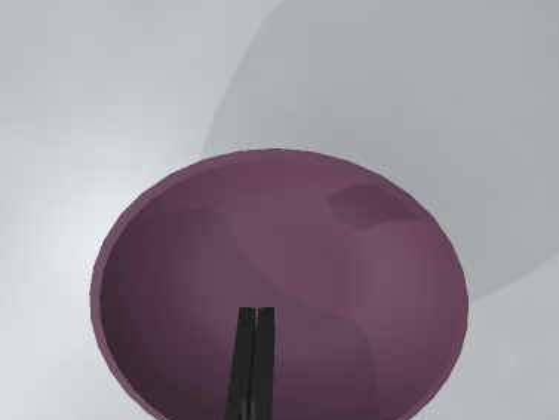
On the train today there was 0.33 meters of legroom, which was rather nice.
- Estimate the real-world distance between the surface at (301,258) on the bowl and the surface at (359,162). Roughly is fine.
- roughly 0.04 meters
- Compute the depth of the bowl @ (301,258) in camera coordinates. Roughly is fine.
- About 0.19 meters from the camera.
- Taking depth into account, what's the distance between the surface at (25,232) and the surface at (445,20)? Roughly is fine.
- Straight line: 0.15 meters.
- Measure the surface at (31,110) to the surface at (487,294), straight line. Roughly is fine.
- It comes to 0.16 meters.
